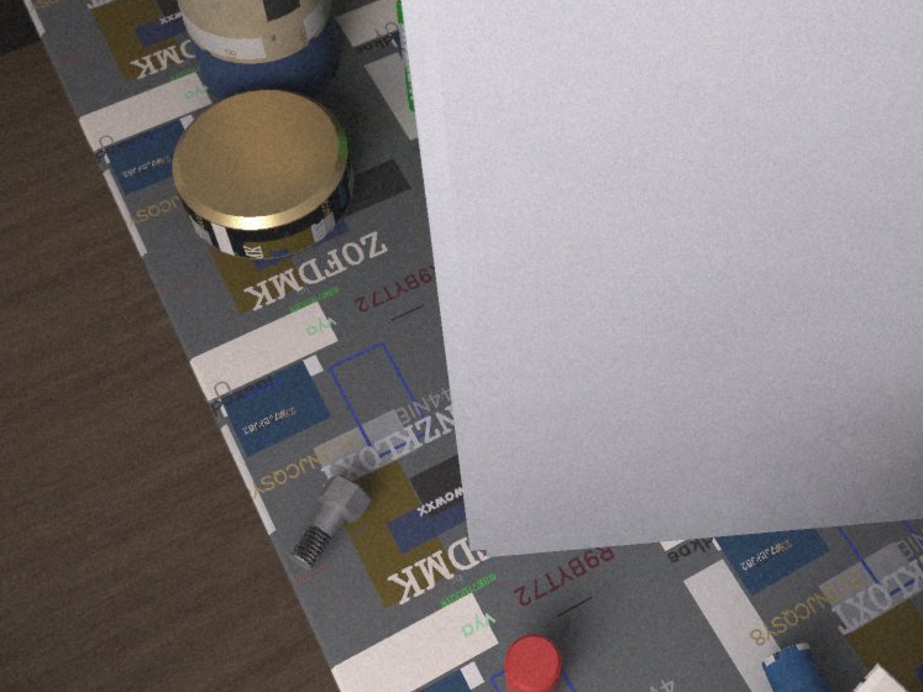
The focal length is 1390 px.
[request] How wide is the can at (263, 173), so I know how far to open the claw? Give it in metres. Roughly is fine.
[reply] 0.08
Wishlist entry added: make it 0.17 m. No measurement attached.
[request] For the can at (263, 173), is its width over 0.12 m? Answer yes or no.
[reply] no
